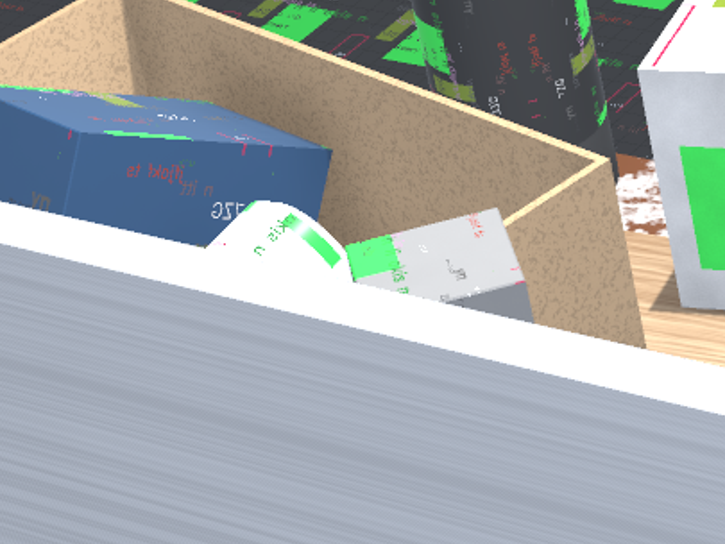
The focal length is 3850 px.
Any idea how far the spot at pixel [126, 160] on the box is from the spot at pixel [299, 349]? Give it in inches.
29.2 in
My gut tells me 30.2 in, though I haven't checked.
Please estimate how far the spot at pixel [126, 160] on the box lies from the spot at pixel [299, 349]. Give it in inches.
29.2 in
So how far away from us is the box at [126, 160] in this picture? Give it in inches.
74.1 in
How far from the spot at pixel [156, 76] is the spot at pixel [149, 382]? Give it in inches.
35.2 in
